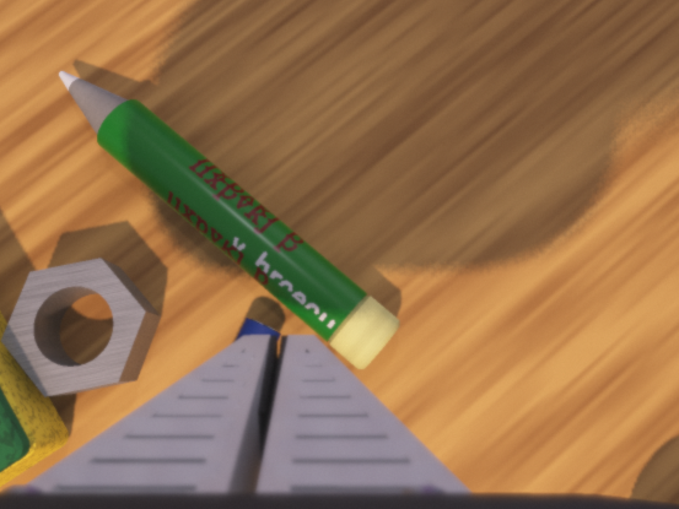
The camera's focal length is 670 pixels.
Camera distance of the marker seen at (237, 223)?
6.8 in

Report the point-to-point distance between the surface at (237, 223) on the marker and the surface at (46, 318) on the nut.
2.2 in

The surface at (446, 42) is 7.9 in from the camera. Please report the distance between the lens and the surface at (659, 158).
7.7 in

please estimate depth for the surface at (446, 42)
7.9 in

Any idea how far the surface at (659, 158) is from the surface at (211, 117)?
5.2 in

